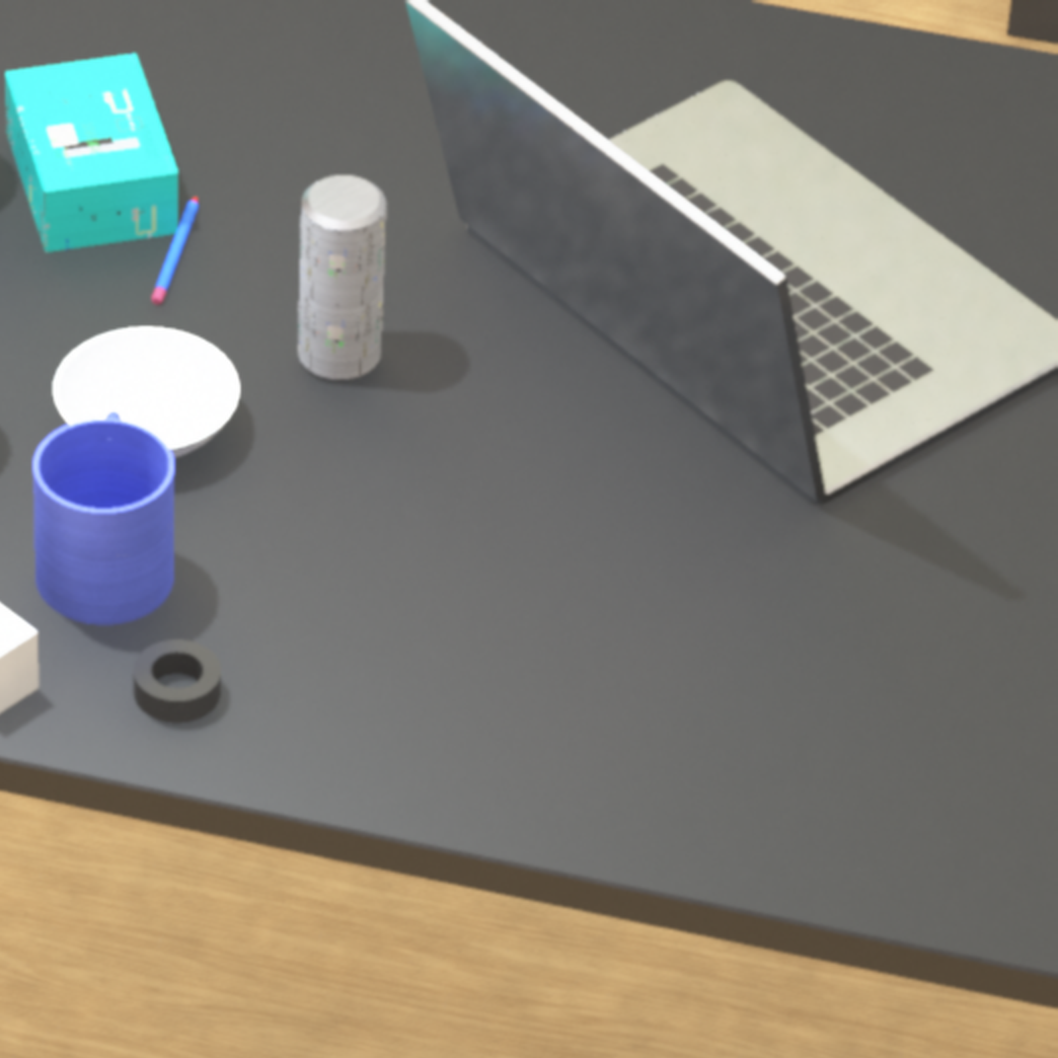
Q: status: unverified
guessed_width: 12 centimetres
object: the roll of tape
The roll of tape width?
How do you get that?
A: Distance from the camera: about 366.9 cm
Endpoints: (135, 680), (220, 680)
Size in pixels = 220 - 135 = 85 px
Focal length: about 6050 px
Physical size = distance from the camera * size in pixels / focal length = 366.9 * 85 / 6050 = 5.2 cm
